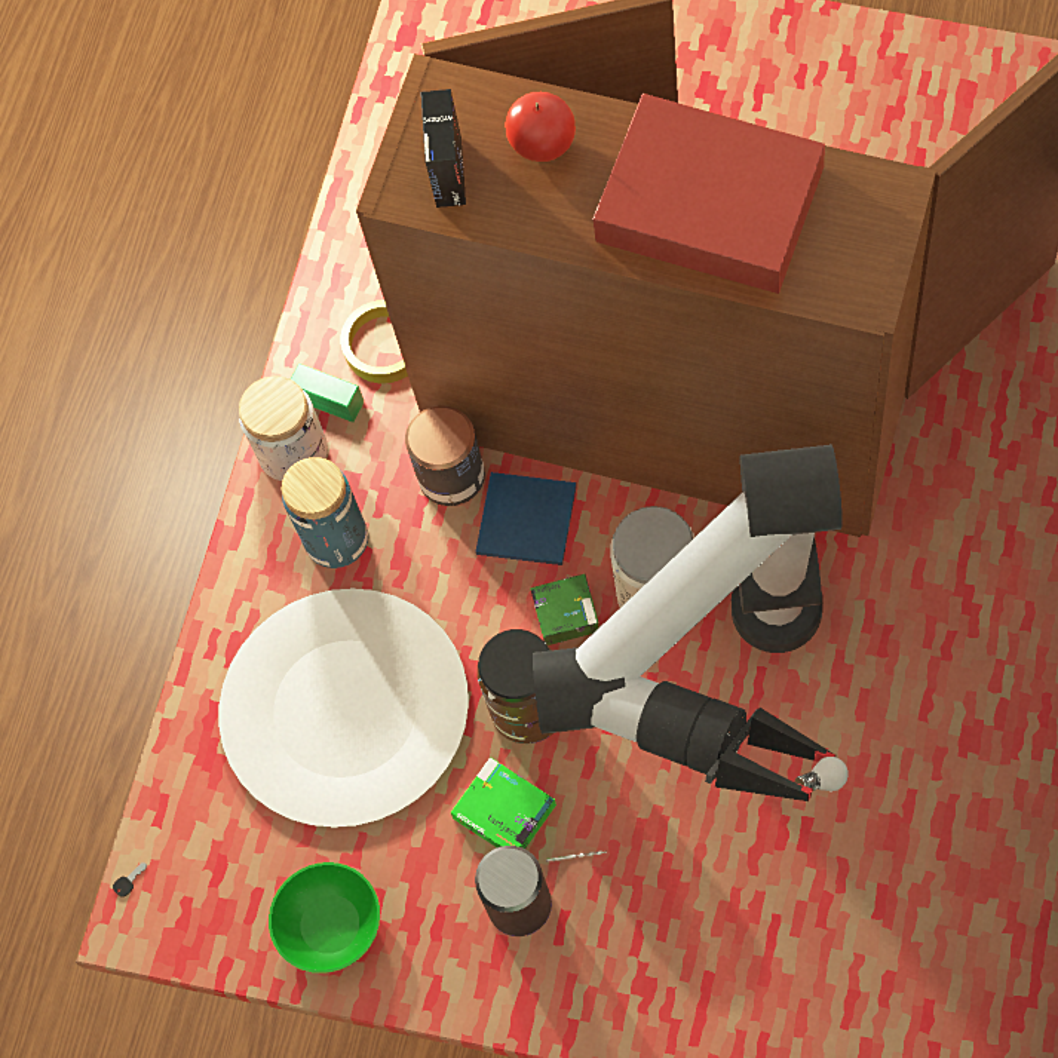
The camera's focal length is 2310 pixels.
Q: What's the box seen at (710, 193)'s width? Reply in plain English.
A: The width across the box seen at (710, 193) works out to 0.18m.
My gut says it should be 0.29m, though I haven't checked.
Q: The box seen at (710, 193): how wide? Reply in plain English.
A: The width across the box seen at (710, 193) works out to 0.18m.
